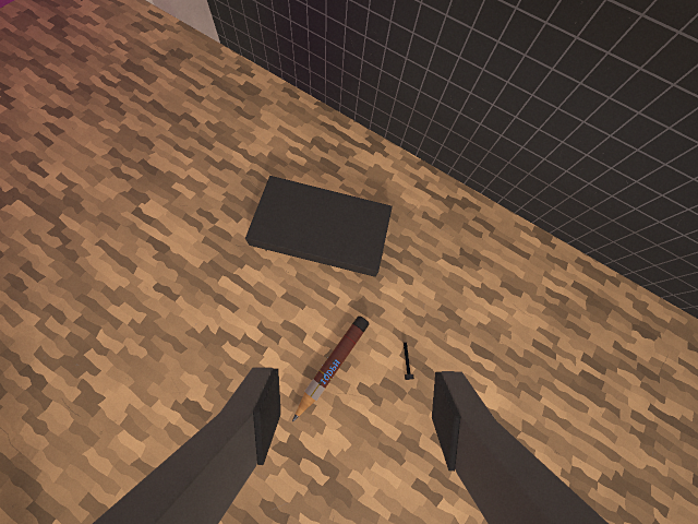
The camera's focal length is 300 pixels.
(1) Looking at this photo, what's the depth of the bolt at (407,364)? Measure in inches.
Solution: 12
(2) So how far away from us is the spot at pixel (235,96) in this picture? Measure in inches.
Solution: 16.2
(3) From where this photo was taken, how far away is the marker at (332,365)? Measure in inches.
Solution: 11.5
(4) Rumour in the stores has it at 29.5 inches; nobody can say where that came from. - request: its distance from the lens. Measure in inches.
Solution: 11.5
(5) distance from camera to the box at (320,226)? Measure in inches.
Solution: 13.1
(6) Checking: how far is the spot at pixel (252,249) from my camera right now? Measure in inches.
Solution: 13.4
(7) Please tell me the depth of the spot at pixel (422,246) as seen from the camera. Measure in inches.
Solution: 14.1
